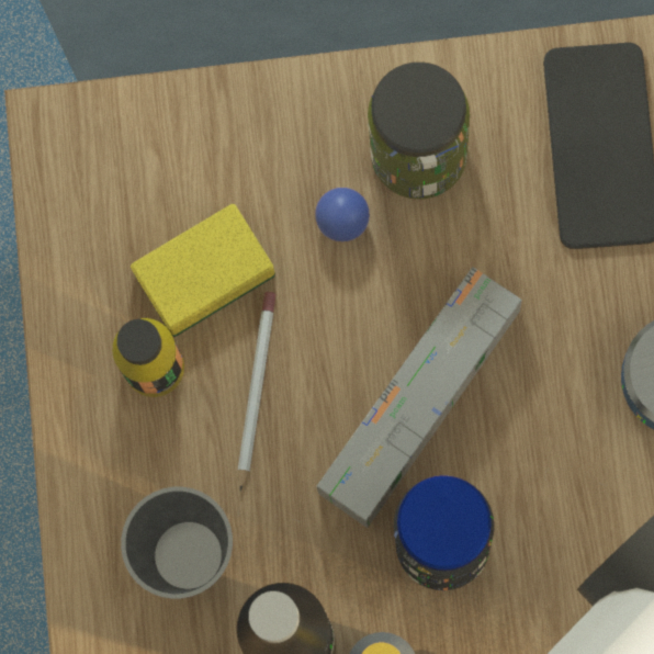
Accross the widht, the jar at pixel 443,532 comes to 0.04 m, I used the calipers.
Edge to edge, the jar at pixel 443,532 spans 0.04 m.
